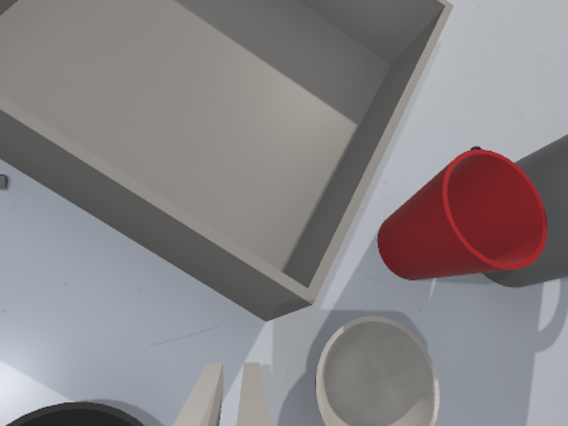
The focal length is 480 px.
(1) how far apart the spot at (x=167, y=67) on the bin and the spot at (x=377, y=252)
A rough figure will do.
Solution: 19 cm.
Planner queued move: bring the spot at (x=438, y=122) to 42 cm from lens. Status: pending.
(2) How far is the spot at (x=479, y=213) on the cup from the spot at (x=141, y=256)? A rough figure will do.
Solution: 22 cm.
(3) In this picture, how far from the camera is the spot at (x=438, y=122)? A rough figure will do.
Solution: 40 cm.
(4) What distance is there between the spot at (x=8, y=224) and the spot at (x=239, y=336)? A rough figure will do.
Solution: 14 cm.
